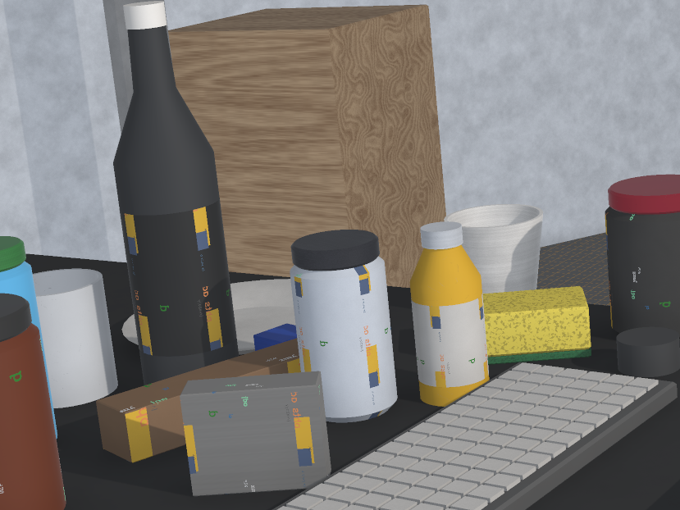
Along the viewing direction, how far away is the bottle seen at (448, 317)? 114.8 cm
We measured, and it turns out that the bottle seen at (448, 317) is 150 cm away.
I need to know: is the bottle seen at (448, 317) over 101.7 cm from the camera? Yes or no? Yes
